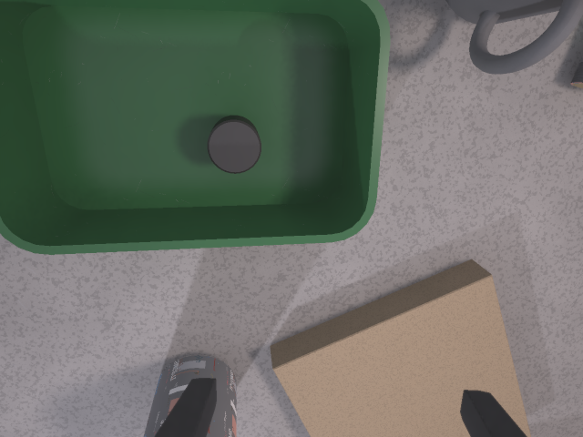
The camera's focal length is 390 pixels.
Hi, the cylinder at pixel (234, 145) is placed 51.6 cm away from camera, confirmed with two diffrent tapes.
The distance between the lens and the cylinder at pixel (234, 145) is 51.6 cm.
